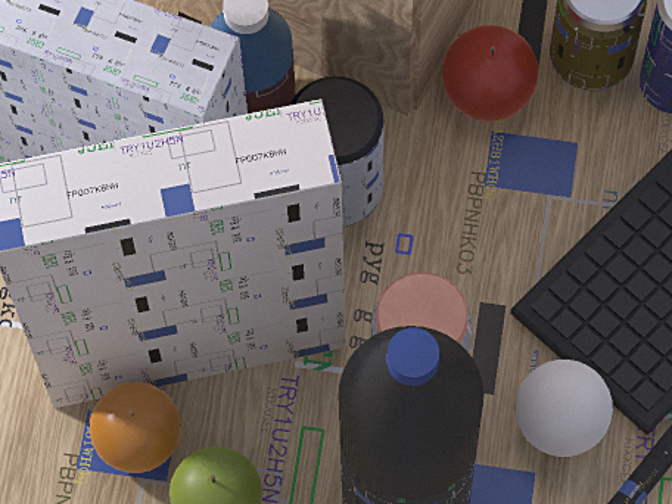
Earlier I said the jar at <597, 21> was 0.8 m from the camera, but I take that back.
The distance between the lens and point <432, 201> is 1.8 m.
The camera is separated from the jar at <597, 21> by 1.7 m.
